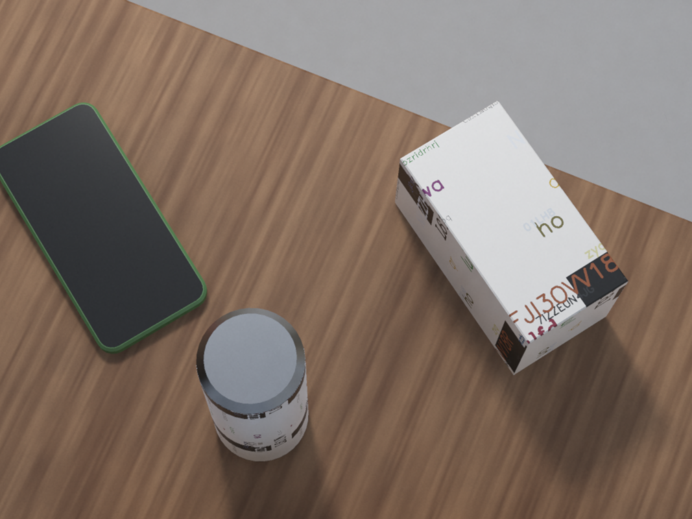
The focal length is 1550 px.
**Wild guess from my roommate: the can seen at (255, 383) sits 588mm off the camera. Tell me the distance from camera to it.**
747mm

